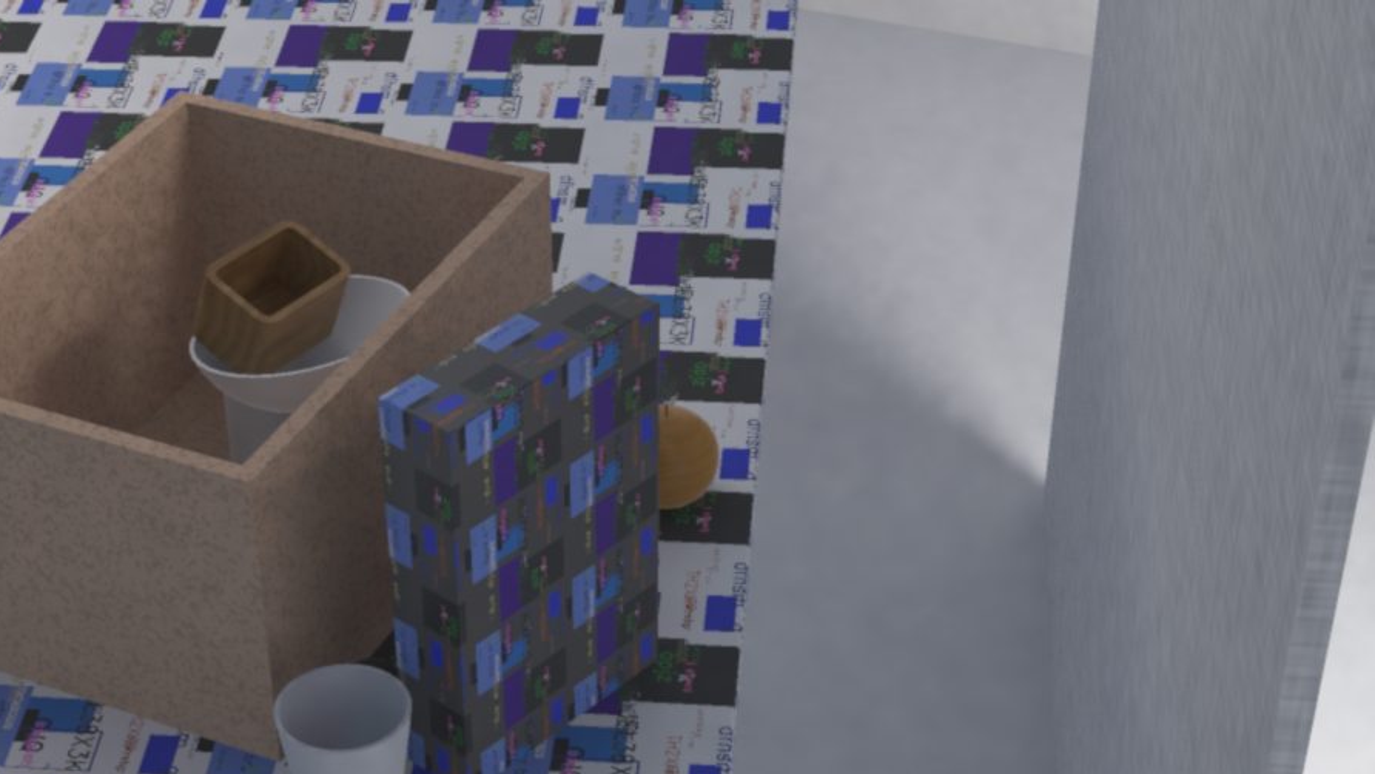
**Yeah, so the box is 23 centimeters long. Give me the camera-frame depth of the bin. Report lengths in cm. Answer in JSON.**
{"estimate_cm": 156}

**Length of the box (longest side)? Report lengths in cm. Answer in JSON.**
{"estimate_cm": 23}

